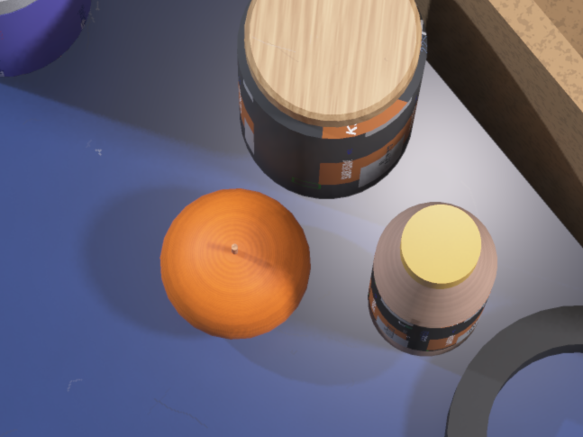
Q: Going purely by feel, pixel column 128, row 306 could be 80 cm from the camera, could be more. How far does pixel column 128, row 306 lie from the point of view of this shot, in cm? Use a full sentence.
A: Pixel column 128, row 306 has a depth from the camera of 135 cm.
